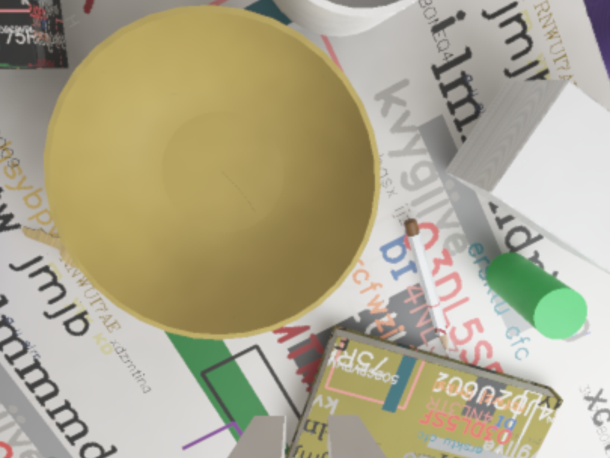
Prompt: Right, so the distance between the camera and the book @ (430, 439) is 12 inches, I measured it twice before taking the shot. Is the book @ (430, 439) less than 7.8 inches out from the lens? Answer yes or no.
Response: no

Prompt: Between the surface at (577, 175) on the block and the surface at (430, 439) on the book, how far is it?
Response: 6.2 inches

